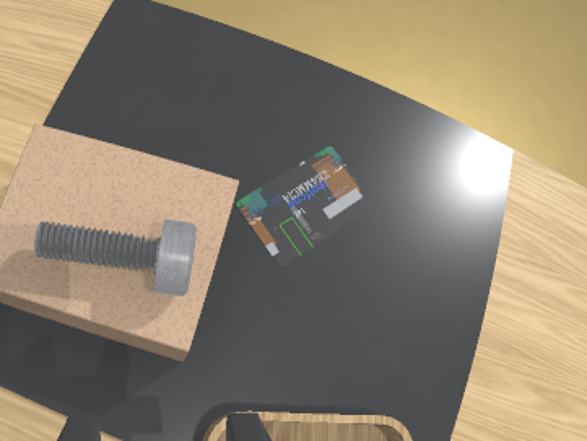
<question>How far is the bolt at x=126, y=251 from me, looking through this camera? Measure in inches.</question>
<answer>11 in</answer>
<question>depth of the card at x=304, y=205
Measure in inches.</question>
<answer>15.8 in</answer>
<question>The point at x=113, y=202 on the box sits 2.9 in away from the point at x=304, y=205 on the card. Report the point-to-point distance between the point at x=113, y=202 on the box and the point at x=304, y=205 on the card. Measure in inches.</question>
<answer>2.9 in</answer>
